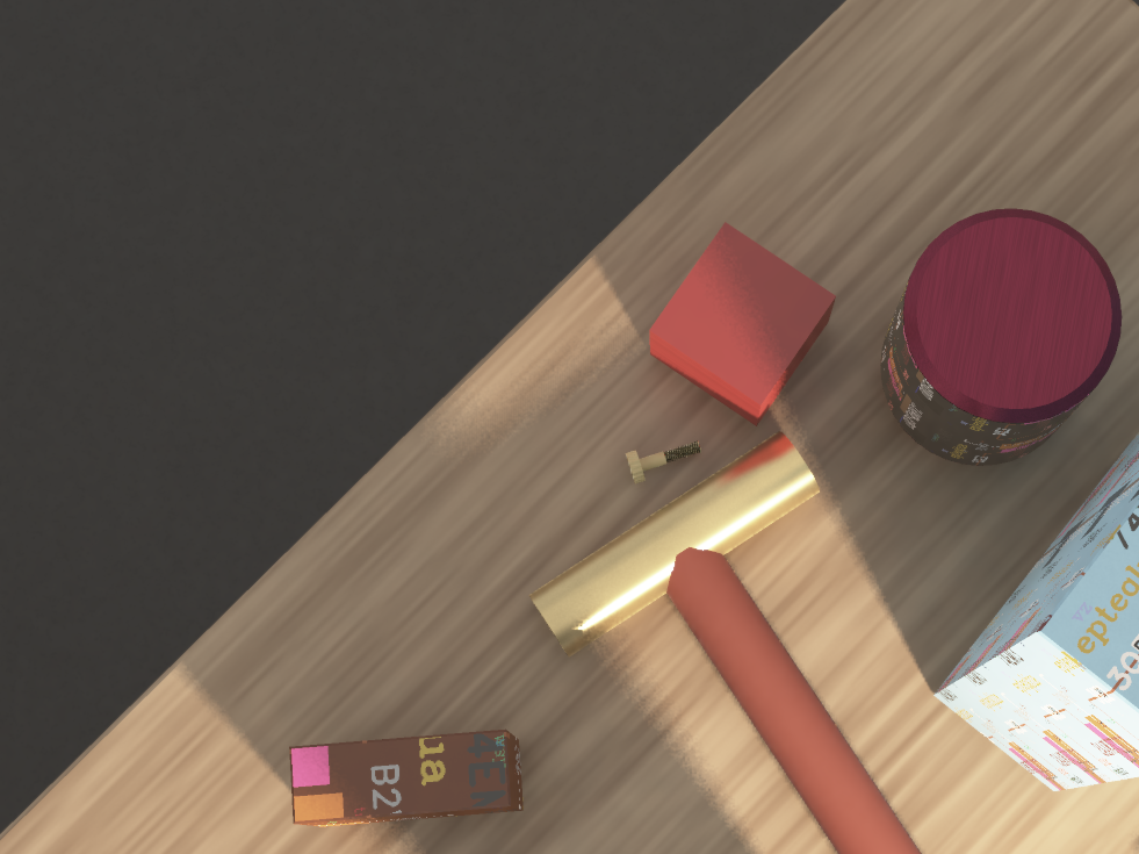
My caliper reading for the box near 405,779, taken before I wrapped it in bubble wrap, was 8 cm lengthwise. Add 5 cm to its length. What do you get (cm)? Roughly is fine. 13 cm.
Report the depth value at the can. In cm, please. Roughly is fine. 92 cm.
